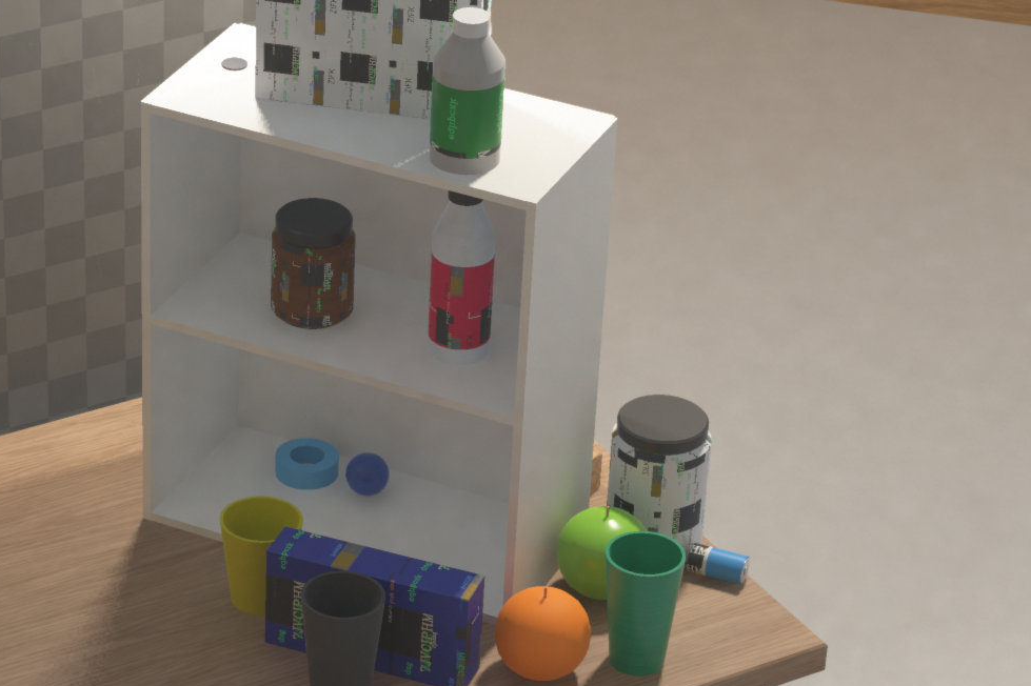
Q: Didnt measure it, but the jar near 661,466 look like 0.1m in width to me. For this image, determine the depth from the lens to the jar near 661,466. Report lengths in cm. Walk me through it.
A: Physical size ≈ 8.6 cm
Edge pixels: (609, 472), (707, 481)
Apparent size = √((707 − 609)² + (481 − 472)²) = 98 px
Focal length ≈ 3730 px
Distance = focal length × physical size ÷ apparent size = 3730 × 8.6 ÷ 98 = 327.3 cm
